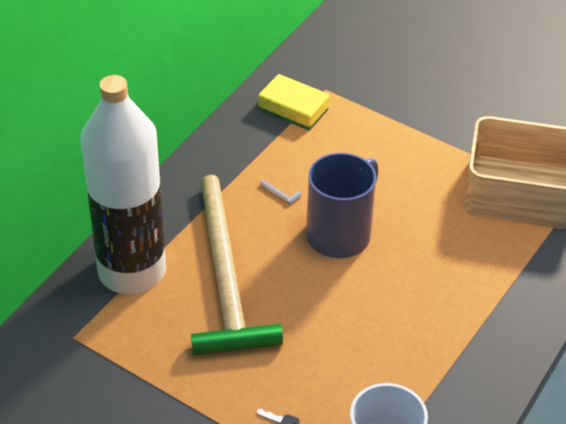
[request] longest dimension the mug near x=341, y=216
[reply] 0.14 meters
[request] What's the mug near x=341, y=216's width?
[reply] 0.08 meters
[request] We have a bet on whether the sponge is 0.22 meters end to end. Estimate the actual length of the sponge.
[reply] 0.09 meters
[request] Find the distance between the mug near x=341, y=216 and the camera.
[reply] 1.65 meters
